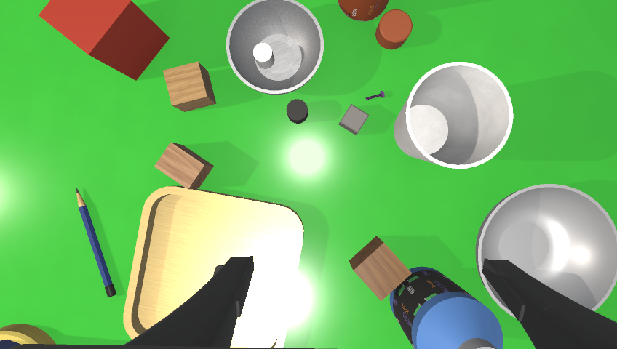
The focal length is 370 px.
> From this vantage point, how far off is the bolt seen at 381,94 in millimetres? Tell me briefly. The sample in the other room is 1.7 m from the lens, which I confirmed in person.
Approximately 376 millimetres.
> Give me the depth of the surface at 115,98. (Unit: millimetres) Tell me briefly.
382 millimetres, roughly.
